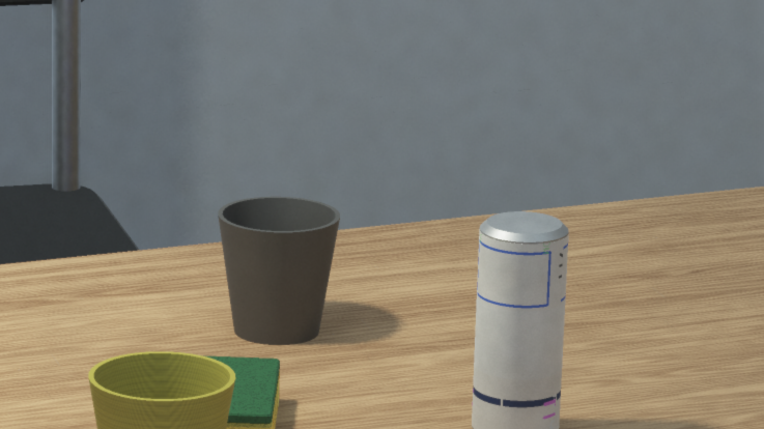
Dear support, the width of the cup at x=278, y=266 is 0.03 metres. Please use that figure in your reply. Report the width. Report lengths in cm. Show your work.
Actual size = 3.0 cm (given)
So the width is 3.0 cm.
